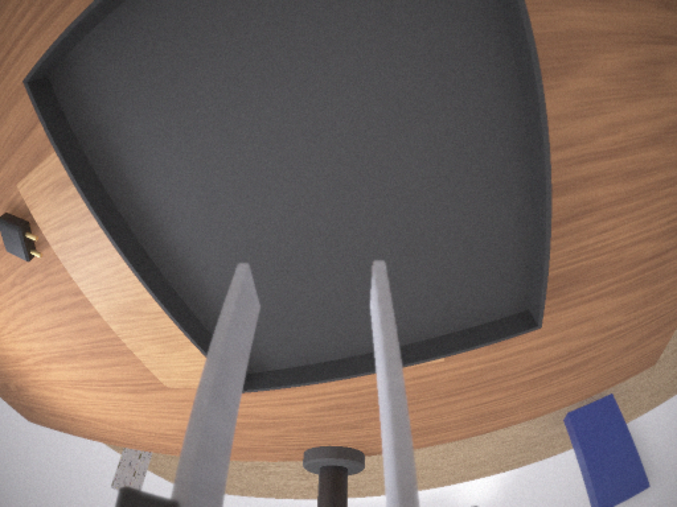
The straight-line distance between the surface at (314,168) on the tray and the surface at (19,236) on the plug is 26 cm.
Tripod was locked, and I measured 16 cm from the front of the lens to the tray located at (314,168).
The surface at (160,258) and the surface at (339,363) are 16 cm apart.
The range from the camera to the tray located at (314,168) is 16 cm.
